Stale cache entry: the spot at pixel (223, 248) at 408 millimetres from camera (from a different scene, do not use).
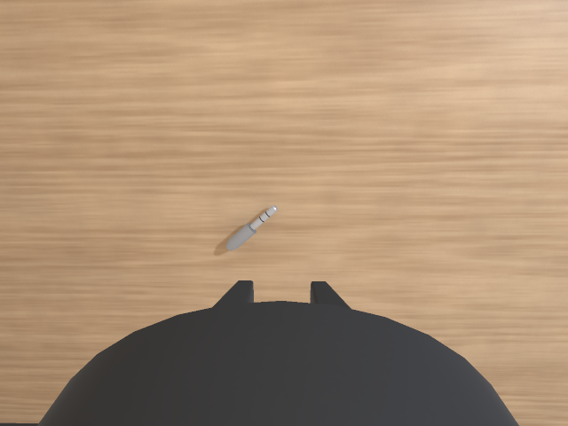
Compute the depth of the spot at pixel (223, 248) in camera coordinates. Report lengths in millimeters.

314 millimetres

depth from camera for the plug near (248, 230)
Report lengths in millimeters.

294 millimetres

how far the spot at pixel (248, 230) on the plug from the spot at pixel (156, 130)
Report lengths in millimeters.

116 millimetres

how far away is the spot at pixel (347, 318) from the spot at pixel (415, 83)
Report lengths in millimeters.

262 millimetres

